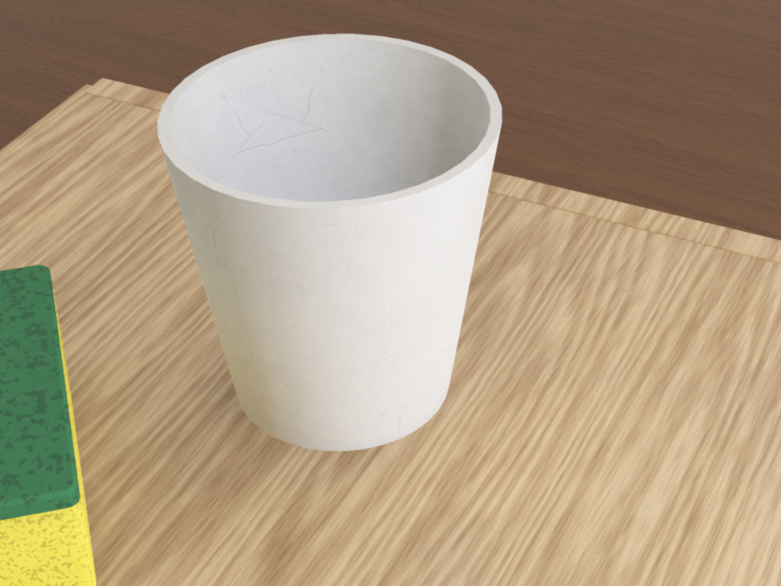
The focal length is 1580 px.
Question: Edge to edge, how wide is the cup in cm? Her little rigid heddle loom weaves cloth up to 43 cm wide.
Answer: 7.9 cm

